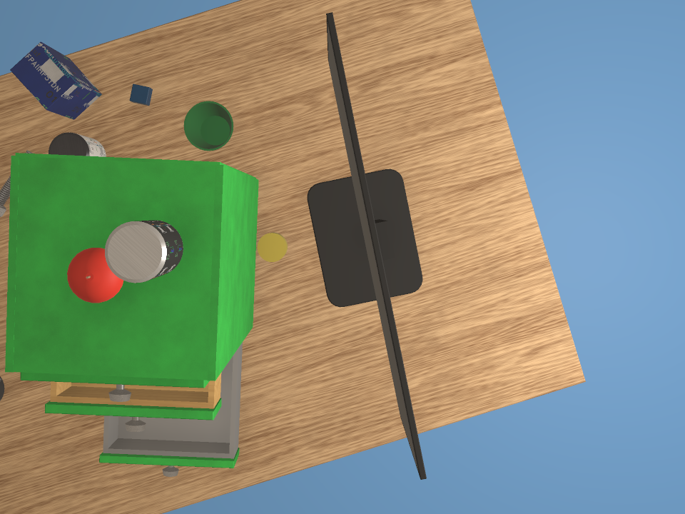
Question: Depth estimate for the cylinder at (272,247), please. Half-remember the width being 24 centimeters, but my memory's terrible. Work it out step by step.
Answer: Physical size ≈ 5.0 cm
Opposite edges: (257, 247), (287, 247)
Apparent size = 287 − 257 = 30 px
Focal length ≈ 970 px
Distance = focal length × physical size / apparent size = 970 × 5.0 / 30 = 161.7 cm
